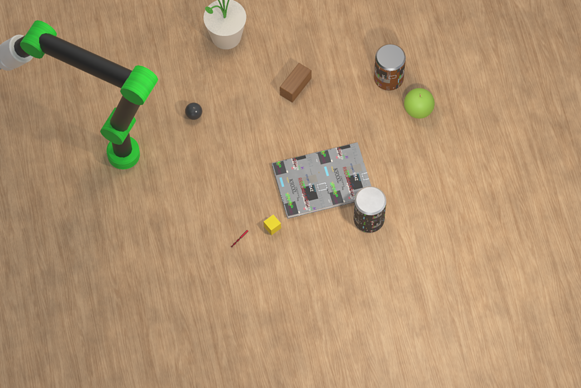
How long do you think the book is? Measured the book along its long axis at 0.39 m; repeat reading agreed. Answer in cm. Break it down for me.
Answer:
Physical size = 39.0 cm, as given
So the length is 39.0 cm.
